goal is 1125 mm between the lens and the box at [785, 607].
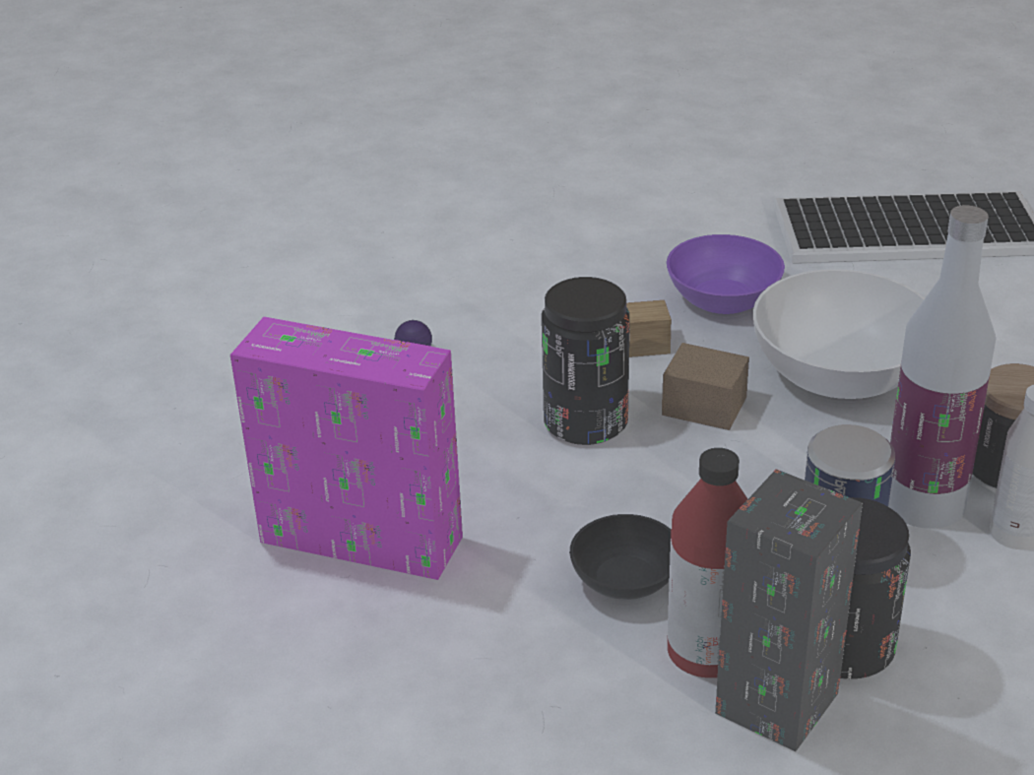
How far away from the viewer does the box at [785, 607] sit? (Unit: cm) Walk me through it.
Actual span ≈ 9.9 cm
Endpoints: (722, 602), (847, 617)
Span in pixels = sqrt((847 - 722)^2 + (617 - 602)^2) = 126 px
Focal length ≈ 1590 px
Distance from the camera = focal length * actual span / span in pixels = 1590 * 9.9 / 126 = 124.9 cm
